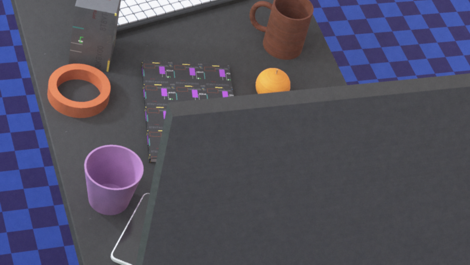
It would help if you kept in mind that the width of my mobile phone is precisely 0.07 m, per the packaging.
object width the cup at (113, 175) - 0.09 m
